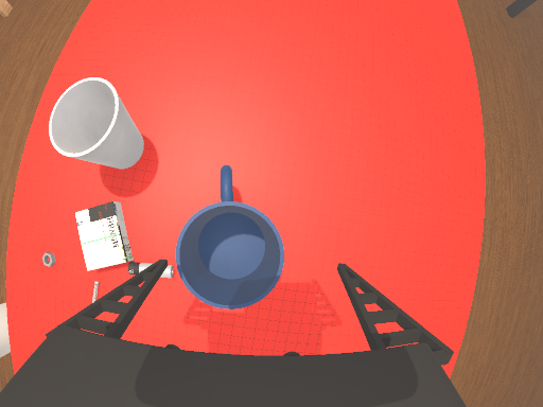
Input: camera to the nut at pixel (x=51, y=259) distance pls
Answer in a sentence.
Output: The depth is 25.2 centimeters.
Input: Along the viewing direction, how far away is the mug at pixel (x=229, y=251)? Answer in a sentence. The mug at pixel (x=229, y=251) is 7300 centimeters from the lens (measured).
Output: 7300 centimeters can't be right. It looks like about 28.8 centimeters.
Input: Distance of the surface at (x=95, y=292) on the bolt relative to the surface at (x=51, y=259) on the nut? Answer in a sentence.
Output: I get 7.4 centimeters.
